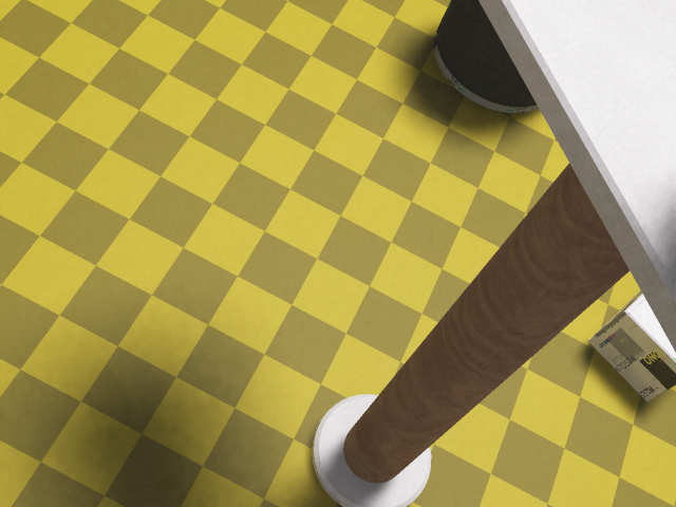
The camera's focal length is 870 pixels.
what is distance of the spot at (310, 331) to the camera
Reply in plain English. The scene depth at the spot at (310, 331) is 17.1 inches.
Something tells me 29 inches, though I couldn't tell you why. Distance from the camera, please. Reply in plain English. The range from the camera to the spot at (310, 331) is 17.1 inches.
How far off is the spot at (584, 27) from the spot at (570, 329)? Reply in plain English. The straight-line distance between the spot at (570, 329) and the spot at (584, 27) is 12.6 inches.
